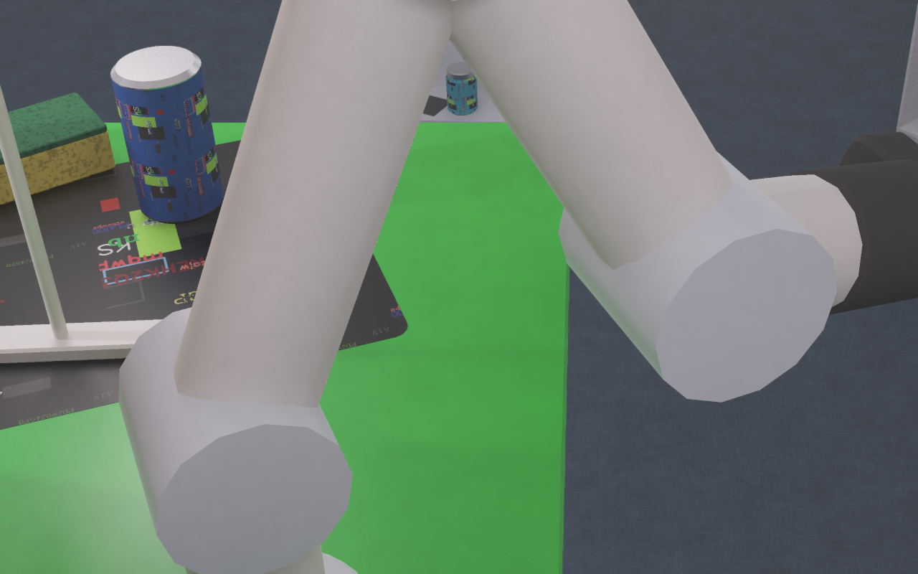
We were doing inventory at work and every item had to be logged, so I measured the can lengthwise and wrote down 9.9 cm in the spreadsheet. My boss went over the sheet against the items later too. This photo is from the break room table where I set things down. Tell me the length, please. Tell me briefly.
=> 9.9 cm end to end.
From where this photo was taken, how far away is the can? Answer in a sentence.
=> That's 71.8 cm.
